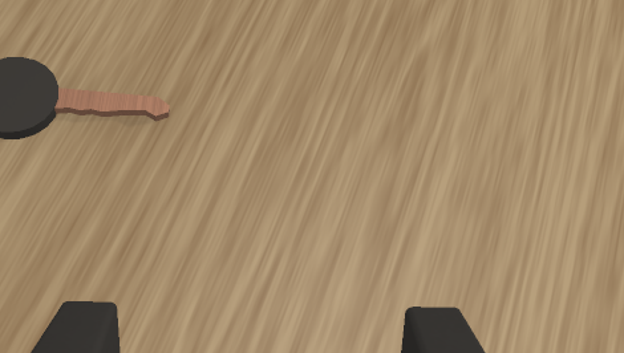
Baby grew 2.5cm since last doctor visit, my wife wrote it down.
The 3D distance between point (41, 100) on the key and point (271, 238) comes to 6.5cm.
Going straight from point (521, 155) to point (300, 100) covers 5.8cm.
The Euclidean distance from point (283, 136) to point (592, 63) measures 9.1cm.
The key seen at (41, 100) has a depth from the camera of 17.4cm.
